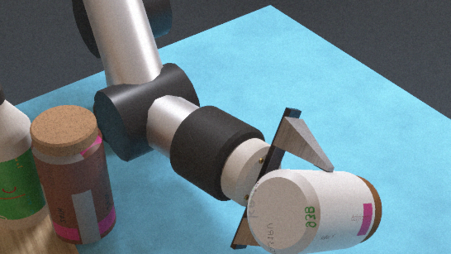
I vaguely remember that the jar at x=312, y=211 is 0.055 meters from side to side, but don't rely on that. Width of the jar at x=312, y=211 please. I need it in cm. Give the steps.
Distance ≈ 53.6 cm
Endpoints: (314, 170), (314, 252)
Size in the image = 252 - 170 = 82 px
Focal length ≈ 710 px
Real size = distance × size in the image / focal length = 53.6 × 82 / 710 = 6.2 cm
